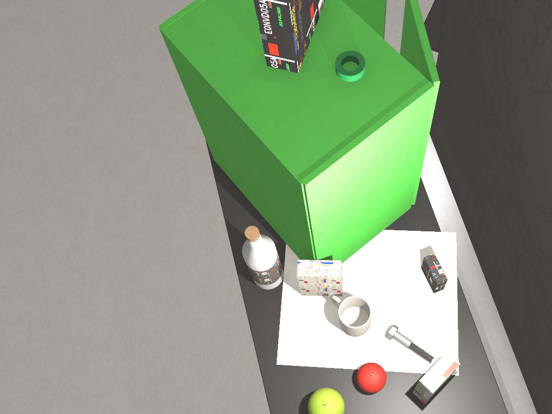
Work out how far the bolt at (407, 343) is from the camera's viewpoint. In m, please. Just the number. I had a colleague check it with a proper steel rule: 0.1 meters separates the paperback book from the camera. 1.61
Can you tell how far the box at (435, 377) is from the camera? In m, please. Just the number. 1.42
